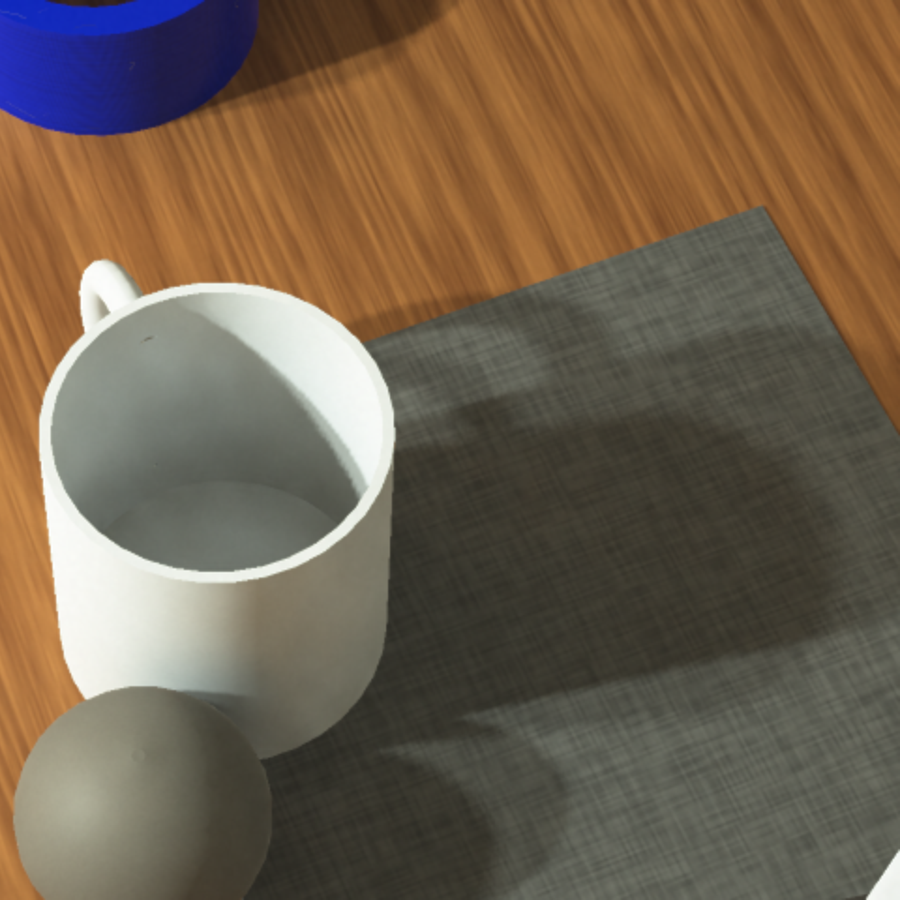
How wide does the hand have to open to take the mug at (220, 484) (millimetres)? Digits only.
88
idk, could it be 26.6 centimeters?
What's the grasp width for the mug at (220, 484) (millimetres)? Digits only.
88
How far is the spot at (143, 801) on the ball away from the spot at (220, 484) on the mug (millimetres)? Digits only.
144
